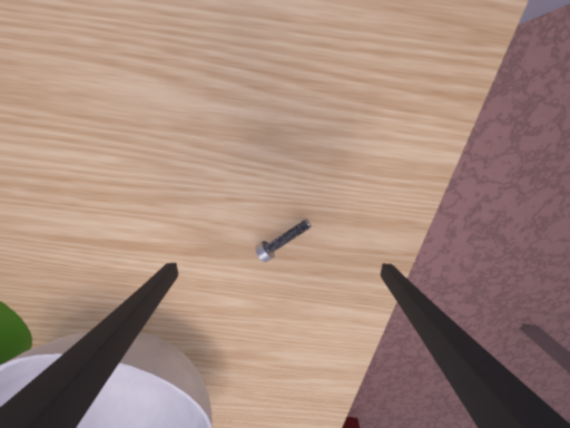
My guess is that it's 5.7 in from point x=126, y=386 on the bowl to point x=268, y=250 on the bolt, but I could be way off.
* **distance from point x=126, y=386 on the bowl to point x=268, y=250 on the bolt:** 9.7 in.
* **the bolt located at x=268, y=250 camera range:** 6.2 in.
